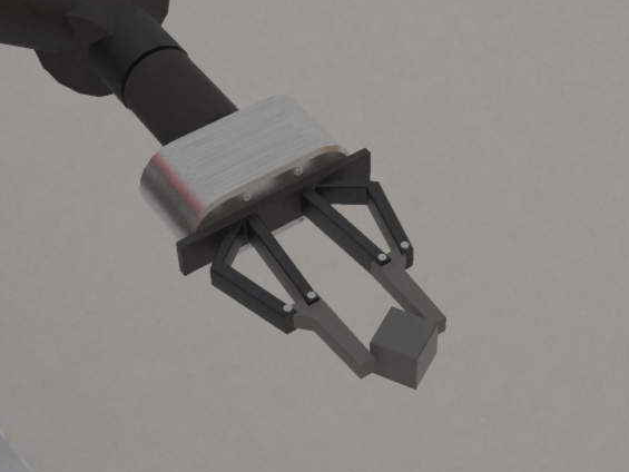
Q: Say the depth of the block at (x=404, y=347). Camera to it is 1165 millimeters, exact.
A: 1165 millimeters
